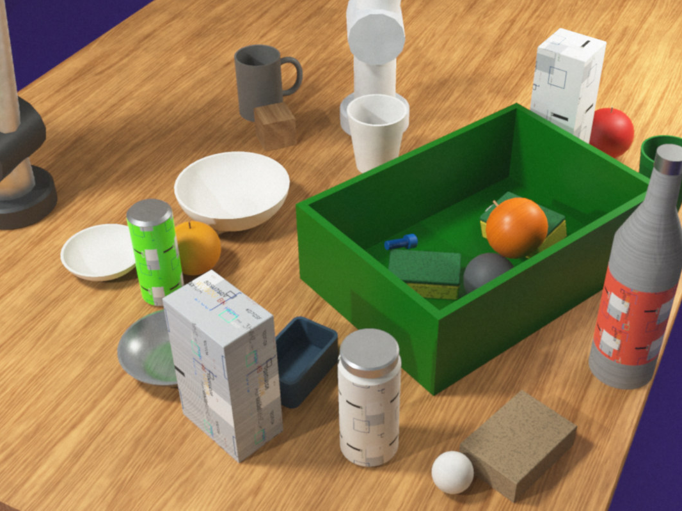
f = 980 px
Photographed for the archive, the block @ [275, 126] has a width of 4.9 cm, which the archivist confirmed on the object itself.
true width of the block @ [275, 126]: 4.9 cm
